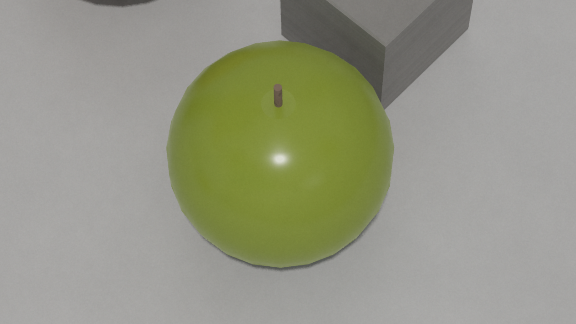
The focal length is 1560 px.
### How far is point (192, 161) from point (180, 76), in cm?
8.1 cm

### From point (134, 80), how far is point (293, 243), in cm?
10.6 cm

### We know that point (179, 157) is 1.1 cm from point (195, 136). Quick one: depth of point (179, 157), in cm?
50.5 cm

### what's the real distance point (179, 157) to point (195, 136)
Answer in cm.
1.1 cm

